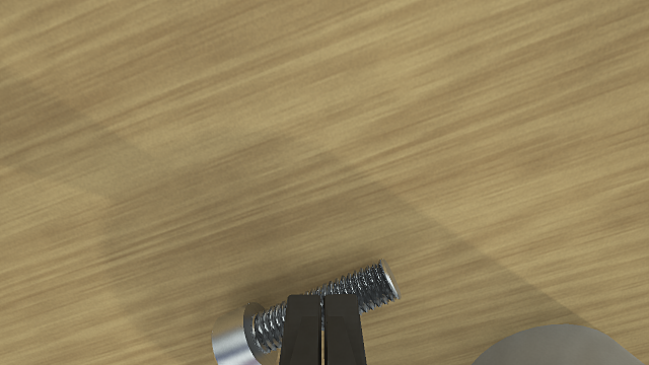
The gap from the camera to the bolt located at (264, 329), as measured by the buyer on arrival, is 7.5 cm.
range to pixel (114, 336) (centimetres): 8.8
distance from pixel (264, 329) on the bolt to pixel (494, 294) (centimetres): 5.2
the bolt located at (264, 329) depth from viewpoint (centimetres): 7.5
